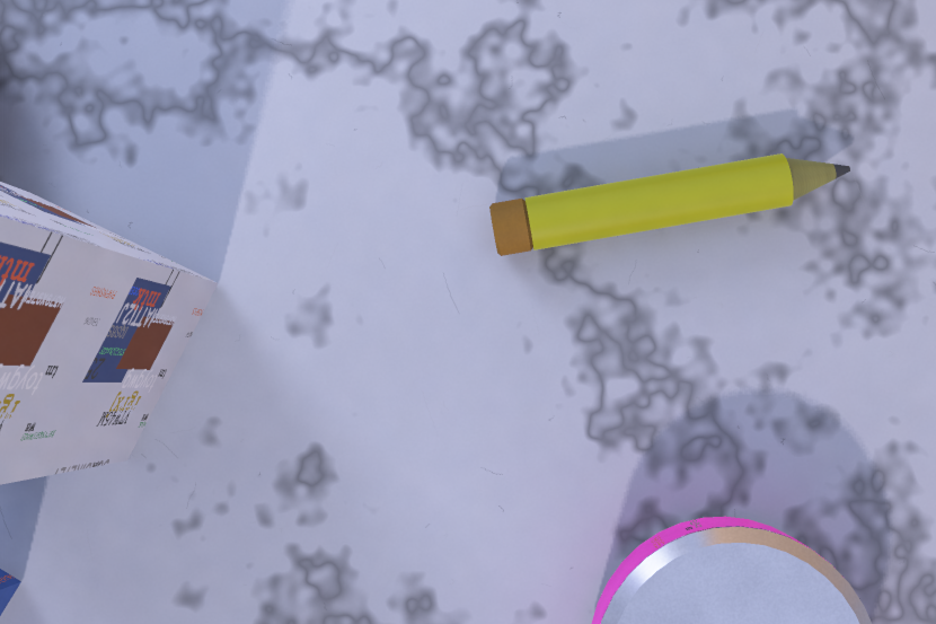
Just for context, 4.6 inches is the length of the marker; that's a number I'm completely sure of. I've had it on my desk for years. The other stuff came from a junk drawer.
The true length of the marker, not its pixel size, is 4.6 inches.
